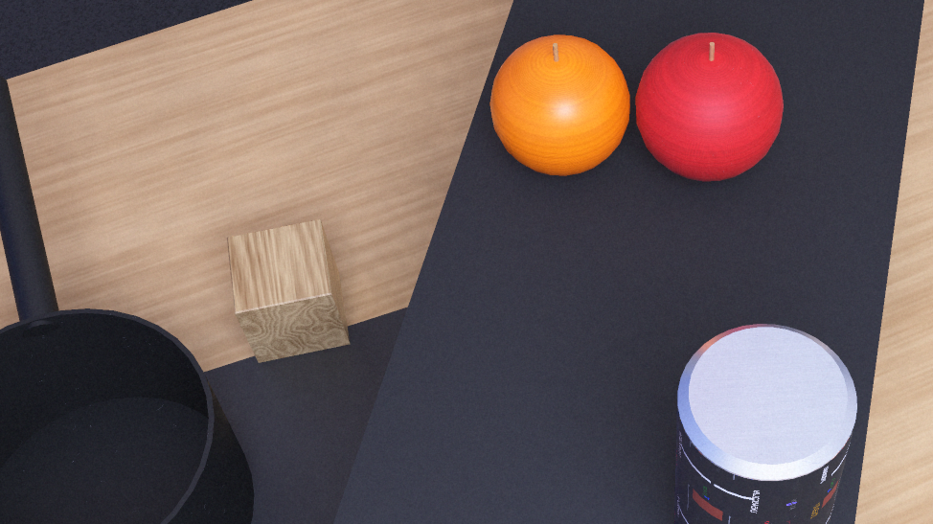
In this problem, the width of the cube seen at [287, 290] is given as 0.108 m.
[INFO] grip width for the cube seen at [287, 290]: 0.108 m.
